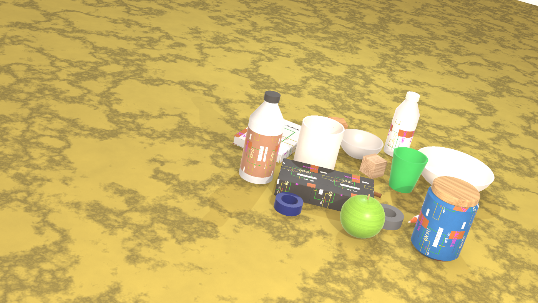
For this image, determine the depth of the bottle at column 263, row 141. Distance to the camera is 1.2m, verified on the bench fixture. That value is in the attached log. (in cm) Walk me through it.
Depth = 120.0 cm (given)
Answer: 120.0 cm
